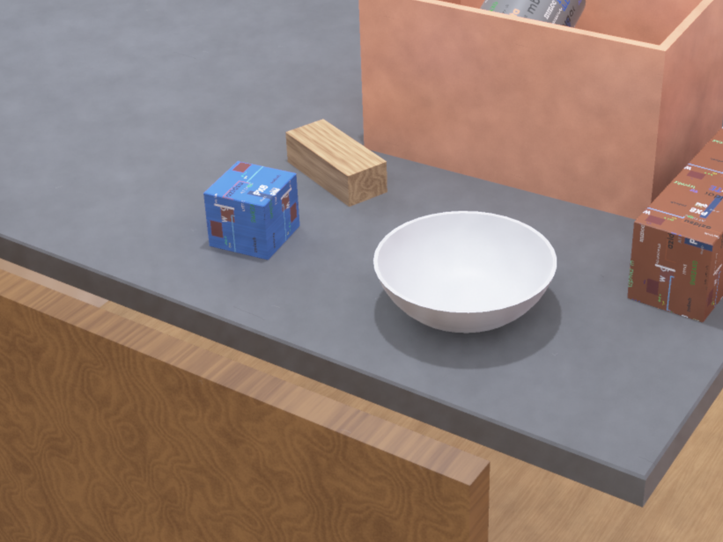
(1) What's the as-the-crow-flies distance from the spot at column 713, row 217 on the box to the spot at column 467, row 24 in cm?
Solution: 29.2cm
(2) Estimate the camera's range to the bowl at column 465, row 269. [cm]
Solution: 118.5cm
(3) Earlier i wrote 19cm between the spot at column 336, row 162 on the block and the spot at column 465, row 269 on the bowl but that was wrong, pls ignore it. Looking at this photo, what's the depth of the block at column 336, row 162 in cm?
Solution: 129.5cm
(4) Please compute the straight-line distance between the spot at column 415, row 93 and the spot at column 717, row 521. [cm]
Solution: 84.1cm
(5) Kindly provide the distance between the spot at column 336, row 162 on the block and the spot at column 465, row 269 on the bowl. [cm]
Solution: 18.7cm
